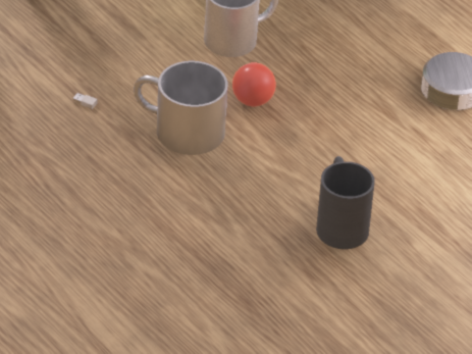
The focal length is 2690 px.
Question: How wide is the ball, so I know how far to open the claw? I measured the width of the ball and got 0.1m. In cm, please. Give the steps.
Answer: True size ~ 10.0 cm (your figure)
No estimate is needed, so the answer is 10.0 cm.
